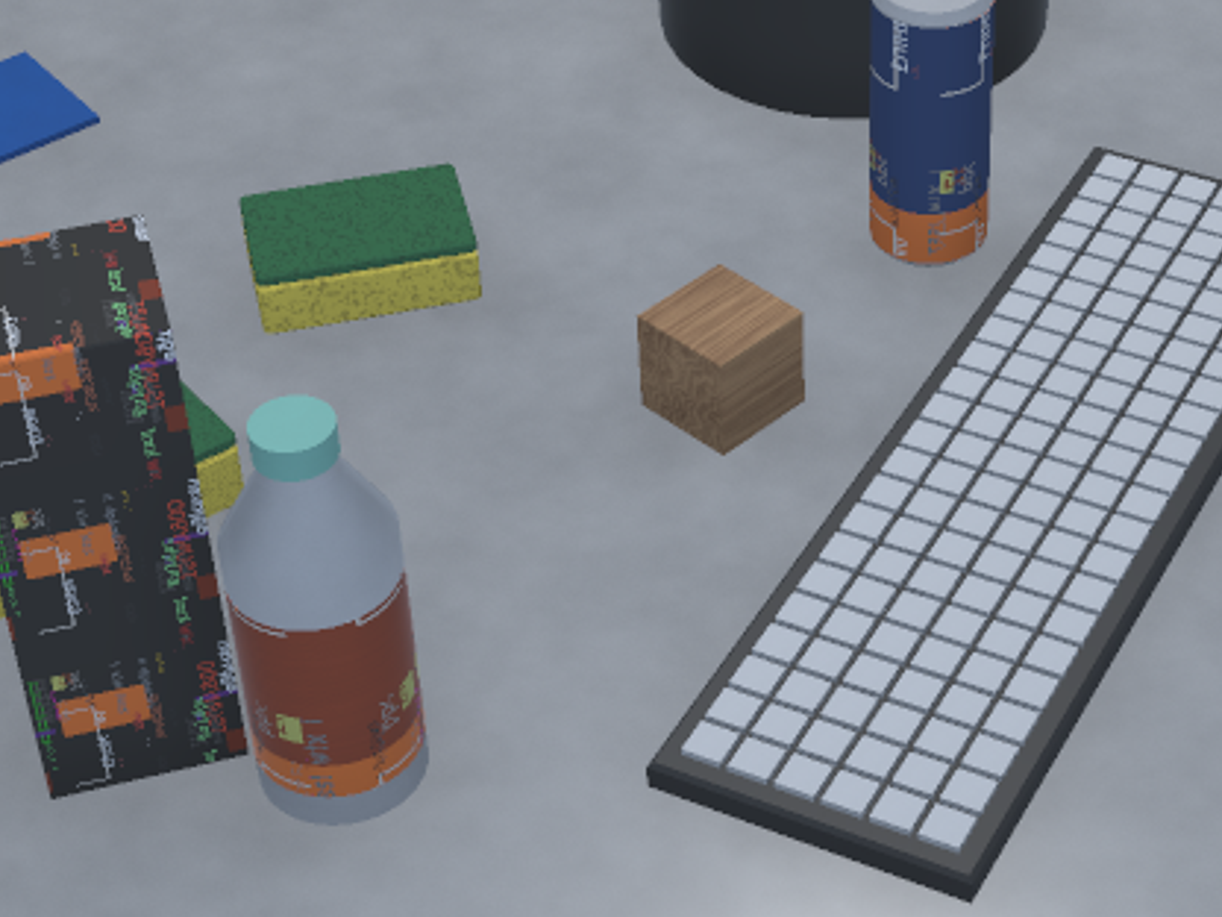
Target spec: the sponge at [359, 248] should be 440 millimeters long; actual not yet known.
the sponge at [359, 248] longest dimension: 96 millimeters
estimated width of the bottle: 60 millimeters
